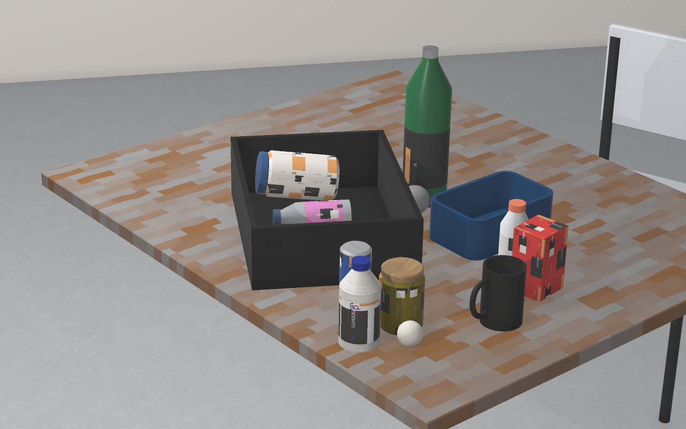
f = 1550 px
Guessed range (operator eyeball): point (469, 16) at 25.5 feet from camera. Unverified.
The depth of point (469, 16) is 20.2 feet.
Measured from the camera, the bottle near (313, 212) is 9.4 feet away.
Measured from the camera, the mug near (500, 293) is 8.4 feet away.
